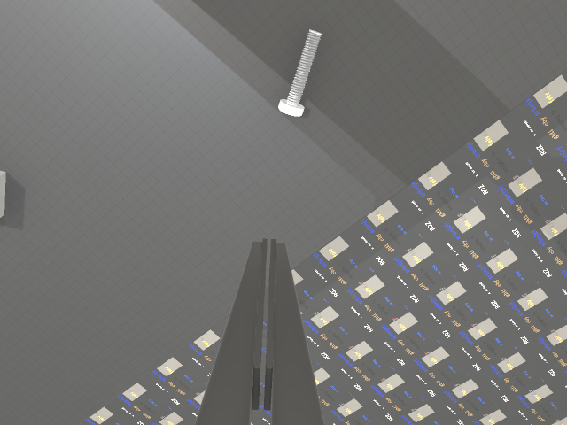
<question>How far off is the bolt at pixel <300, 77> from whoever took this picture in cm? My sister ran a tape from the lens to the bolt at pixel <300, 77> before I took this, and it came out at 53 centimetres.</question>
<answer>53 centimeters</answer>
